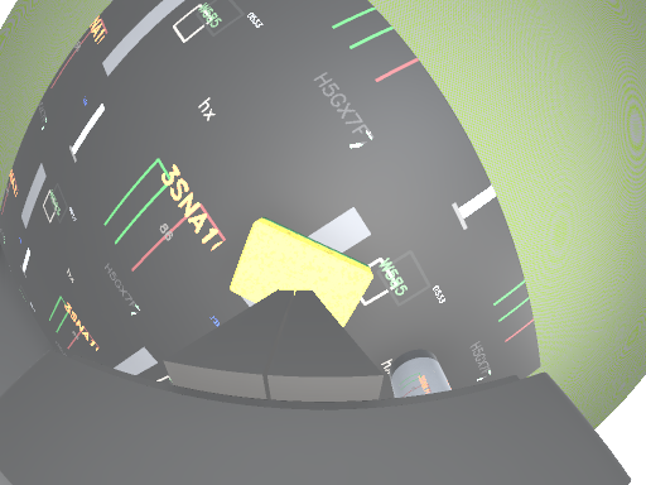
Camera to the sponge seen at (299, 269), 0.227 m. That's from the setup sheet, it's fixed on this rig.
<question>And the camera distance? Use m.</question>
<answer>0.227 m</answer>
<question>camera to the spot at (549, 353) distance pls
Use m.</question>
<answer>1.172 m</answer>
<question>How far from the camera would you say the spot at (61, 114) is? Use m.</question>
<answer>0.212 m</answer>
